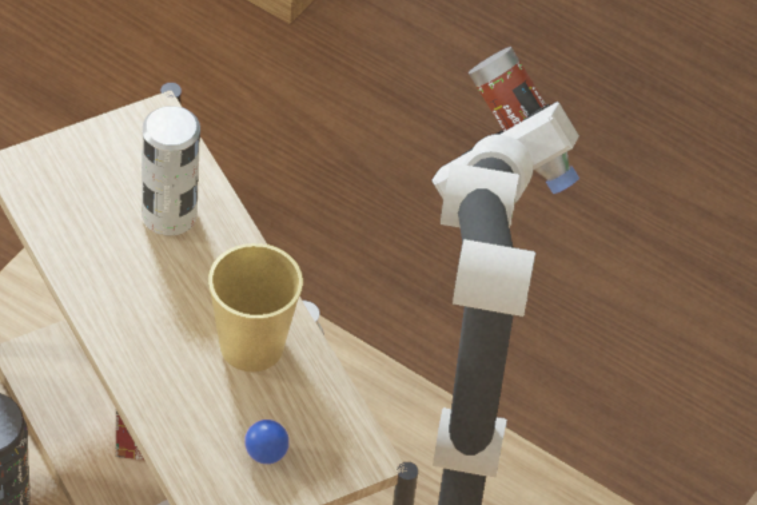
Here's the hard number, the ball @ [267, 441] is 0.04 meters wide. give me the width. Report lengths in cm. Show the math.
Real size = 4.0 cm (from the question)
So the width is 4.0 cm.
